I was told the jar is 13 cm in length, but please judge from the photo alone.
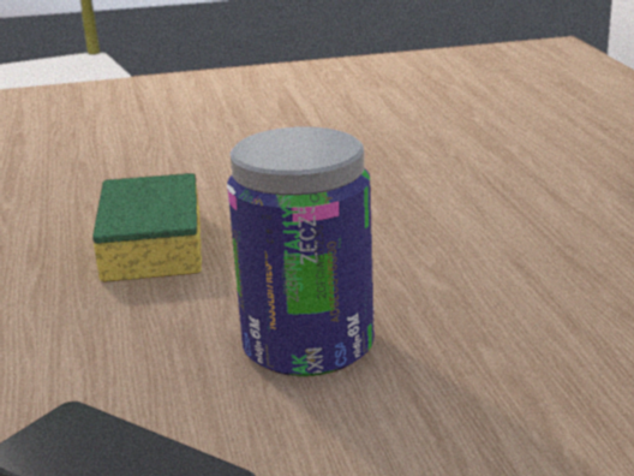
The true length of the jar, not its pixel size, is 15 cm.
